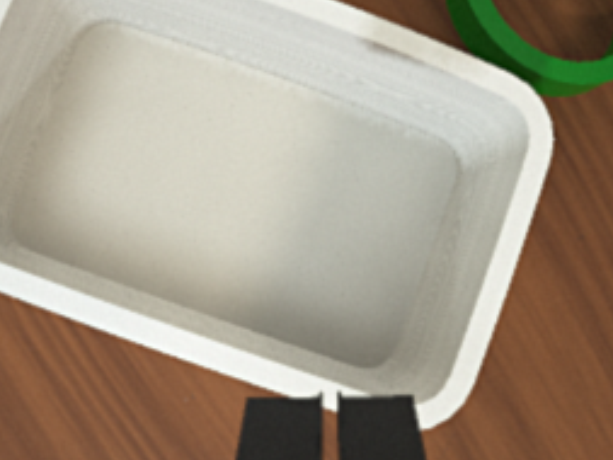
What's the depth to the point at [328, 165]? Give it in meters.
0.277 meters.

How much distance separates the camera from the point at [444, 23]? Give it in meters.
0.287 meters.

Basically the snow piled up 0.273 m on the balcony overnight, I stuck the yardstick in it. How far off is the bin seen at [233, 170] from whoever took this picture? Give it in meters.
0.273 meters.

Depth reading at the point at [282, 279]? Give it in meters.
0.273 meters.

